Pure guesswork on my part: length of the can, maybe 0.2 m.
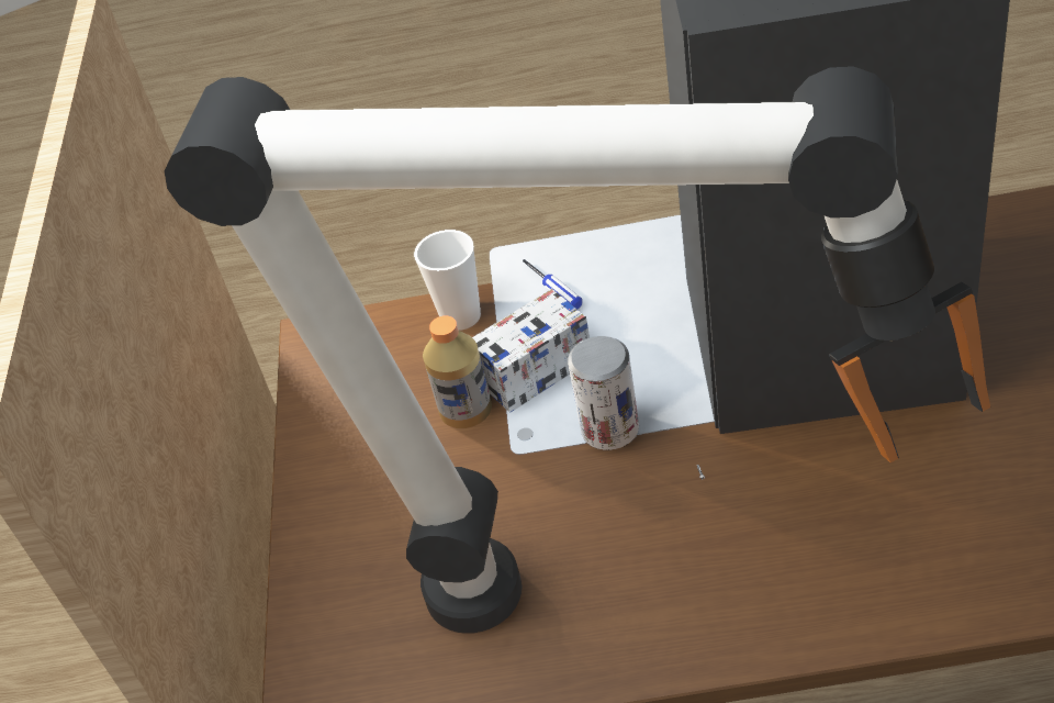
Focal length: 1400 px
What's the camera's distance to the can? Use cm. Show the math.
True size ~ 13.0 cm
Opposite edges: (595, 336), (613, 448)
Size in the image = sqrt((613 - 595)**2 + (448 - 336)**2) = 113 px
Distance from the camera = focal length * true size / size in the image = 1400 * 13.0 / 113 = 161.1 cm
